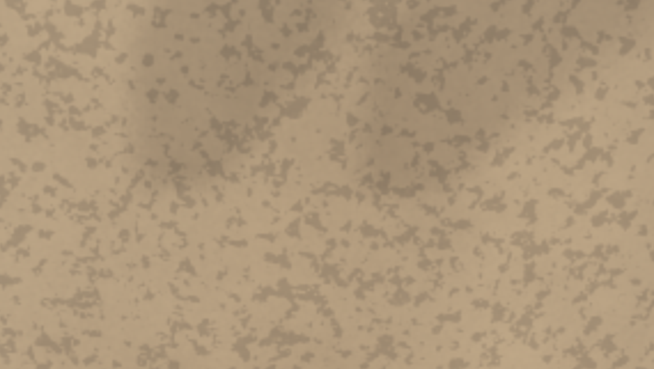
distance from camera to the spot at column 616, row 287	11.5 centimeters
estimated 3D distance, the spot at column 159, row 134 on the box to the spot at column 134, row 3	1.5 centimeters
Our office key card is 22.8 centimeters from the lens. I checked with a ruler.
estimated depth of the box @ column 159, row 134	10.3 centimeters
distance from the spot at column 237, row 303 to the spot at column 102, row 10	4 centimeters
